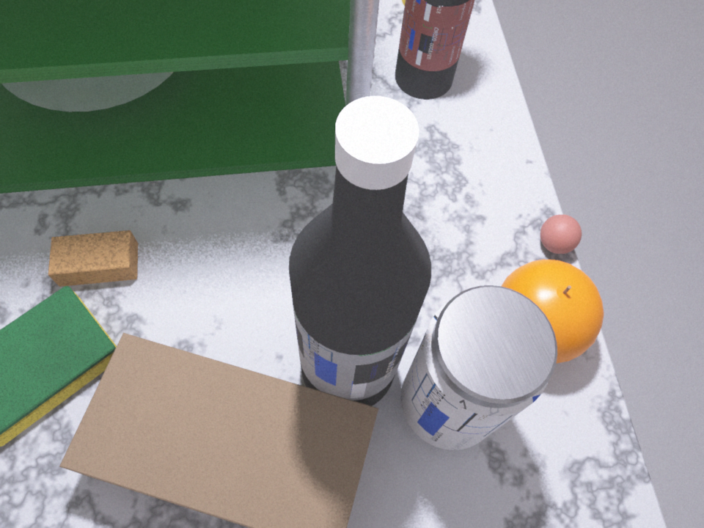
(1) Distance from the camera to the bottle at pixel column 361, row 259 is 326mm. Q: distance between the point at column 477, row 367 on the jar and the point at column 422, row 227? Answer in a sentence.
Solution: In the real scene, the point at column 477, row 367 on the jar and the point at column 422, row 227 are separated by 270mm, point to point.
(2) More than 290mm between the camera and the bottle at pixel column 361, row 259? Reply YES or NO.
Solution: YES
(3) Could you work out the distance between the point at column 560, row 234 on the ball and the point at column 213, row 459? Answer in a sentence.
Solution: A string stretched from the point at column 560, row 234 on the ball to the point at column 213, row 459 would measure 390mm.
